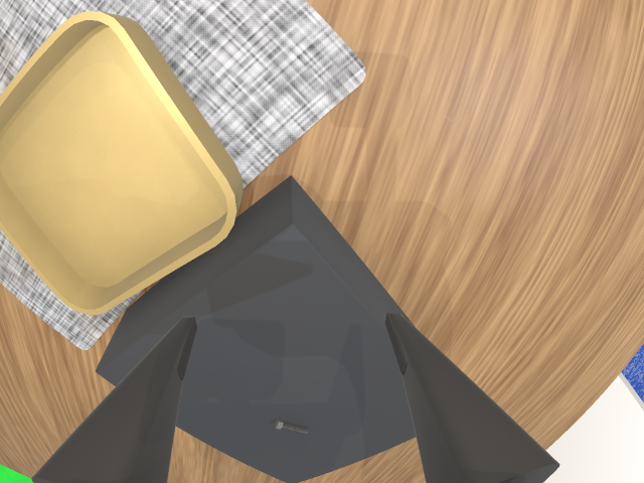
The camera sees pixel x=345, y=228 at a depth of 197 millimeters.
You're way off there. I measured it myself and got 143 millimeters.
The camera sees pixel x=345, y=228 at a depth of 143 millimeters.
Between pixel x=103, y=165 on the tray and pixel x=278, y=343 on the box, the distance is 93 millimeters.
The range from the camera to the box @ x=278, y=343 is 113 millimeters.
